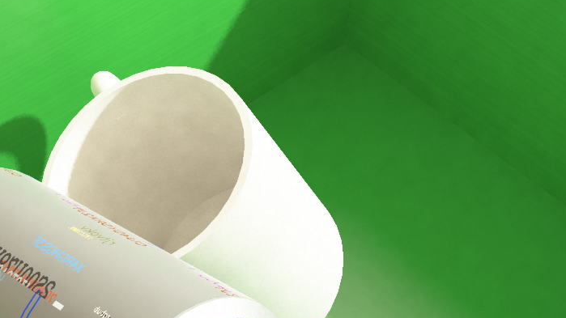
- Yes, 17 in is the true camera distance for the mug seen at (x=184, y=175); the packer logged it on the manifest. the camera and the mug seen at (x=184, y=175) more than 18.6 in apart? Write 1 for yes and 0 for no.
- 0
